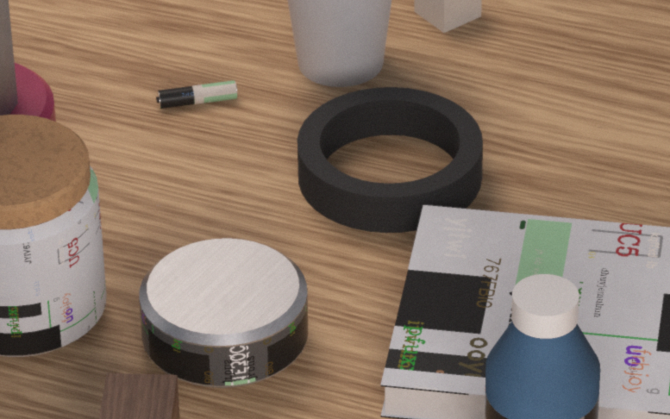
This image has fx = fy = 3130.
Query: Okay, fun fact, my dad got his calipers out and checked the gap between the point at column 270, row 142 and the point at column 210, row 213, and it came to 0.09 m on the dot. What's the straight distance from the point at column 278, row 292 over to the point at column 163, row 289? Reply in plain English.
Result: Straight-line distance, the point at column 278, row 292 to the point at column 163, row 289: 0.07 m.
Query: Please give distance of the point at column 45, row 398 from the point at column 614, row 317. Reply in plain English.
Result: Measured point to point, the point at column 45, row 398 and the point at column 614, row 317 are 0.37 m apart.
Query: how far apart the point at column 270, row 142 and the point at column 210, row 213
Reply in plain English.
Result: The Euclidean distance from the point at column 270, row 142 to the point at column 210, row 213 measures 0.09 m.
